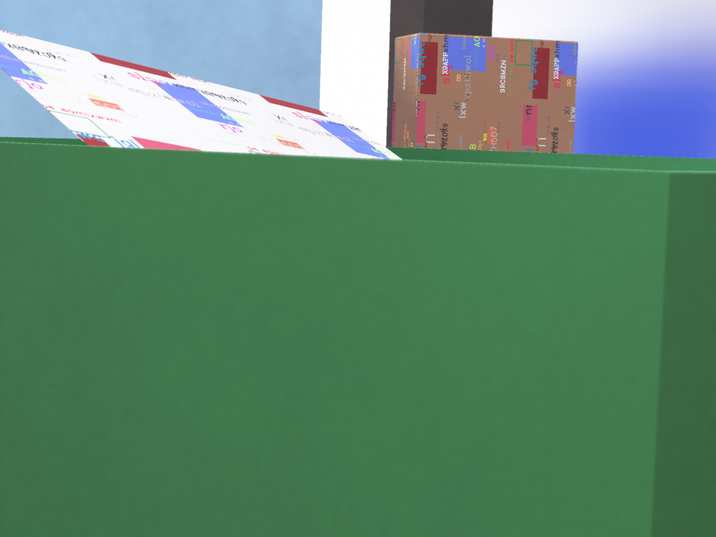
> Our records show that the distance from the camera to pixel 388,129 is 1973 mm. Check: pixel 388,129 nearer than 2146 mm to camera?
Yes
